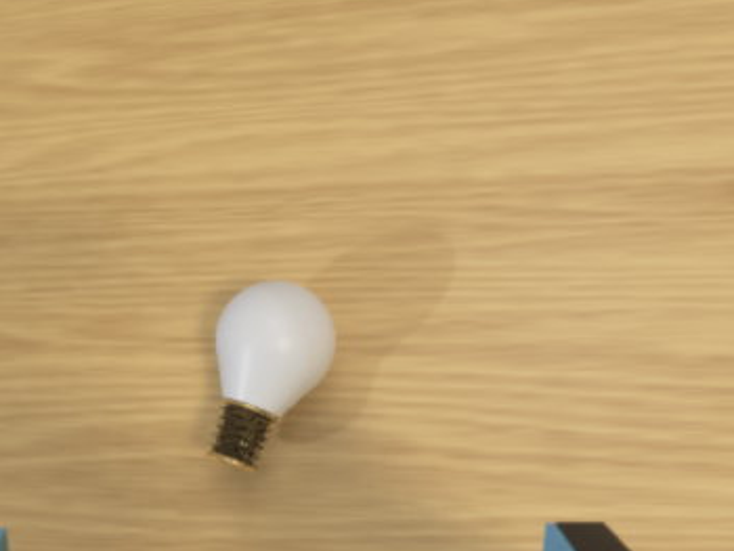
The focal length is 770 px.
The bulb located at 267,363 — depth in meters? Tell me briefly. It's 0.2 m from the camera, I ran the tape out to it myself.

The camera is 0.2 m from the bulb located at 267,363.

